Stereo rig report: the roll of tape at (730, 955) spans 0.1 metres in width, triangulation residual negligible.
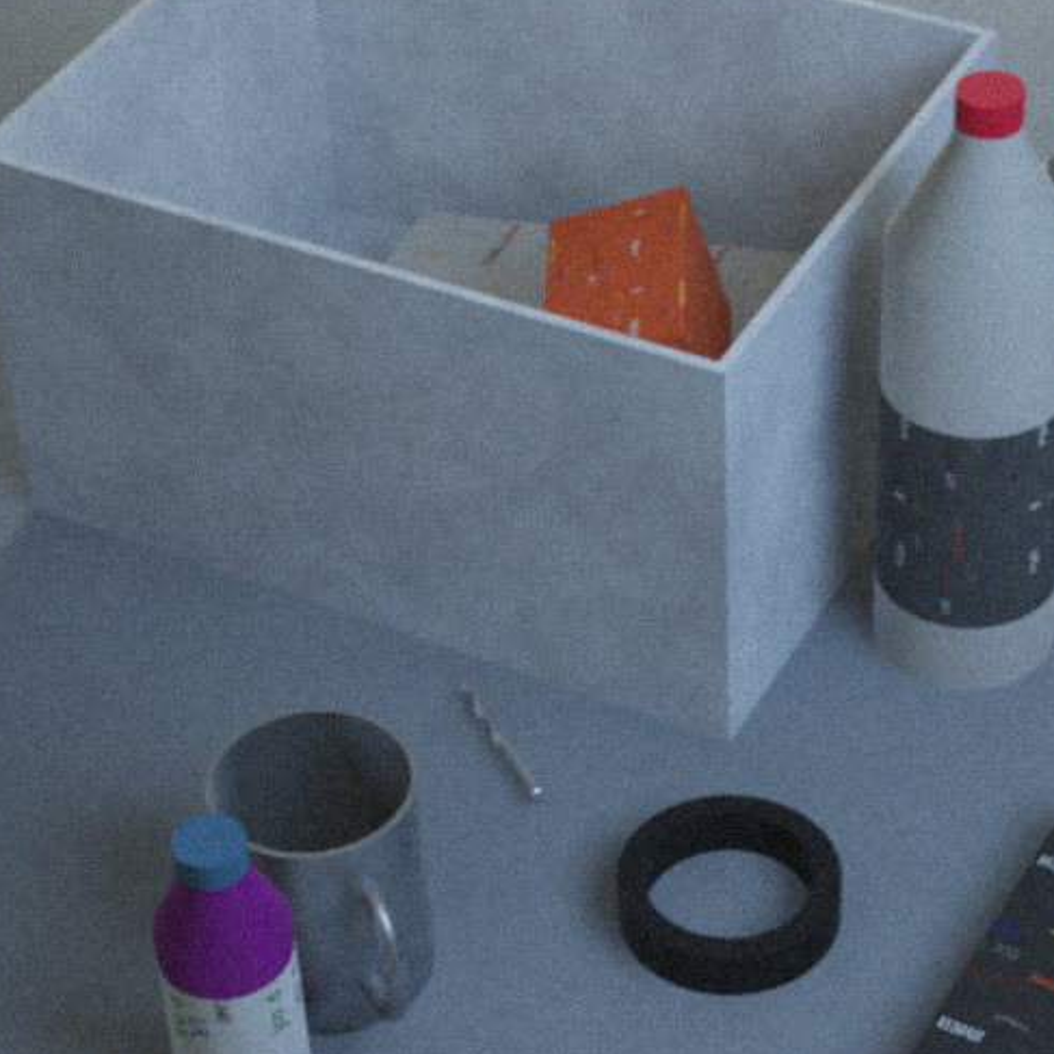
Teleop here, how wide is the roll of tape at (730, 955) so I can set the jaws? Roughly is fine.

0.1 metres

